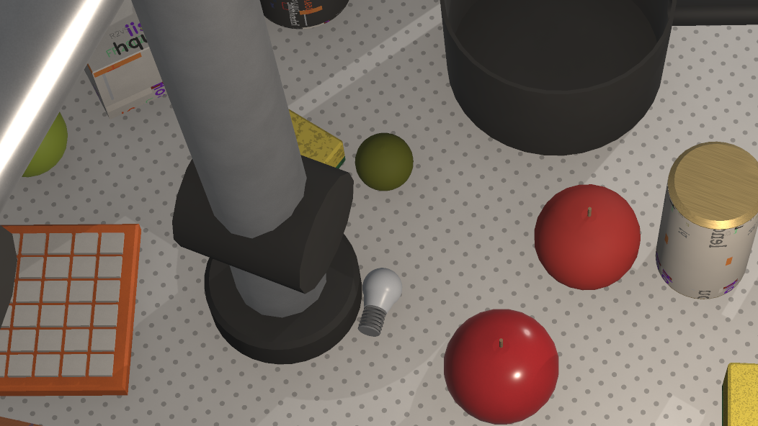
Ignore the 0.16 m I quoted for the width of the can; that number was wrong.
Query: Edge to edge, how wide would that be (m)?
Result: 0.06
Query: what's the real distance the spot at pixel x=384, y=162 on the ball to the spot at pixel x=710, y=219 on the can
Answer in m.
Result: 0.25
